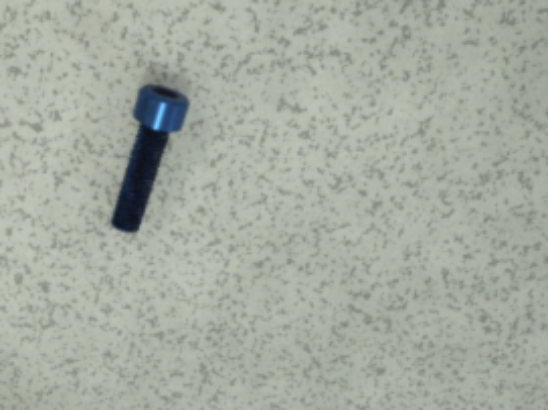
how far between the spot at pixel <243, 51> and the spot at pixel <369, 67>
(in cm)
around 6.1 centimeters
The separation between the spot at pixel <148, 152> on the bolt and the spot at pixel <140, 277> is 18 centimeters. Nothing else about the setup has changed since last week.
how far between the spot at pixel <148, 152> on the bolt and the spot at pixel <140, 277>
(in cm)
18 centimeters
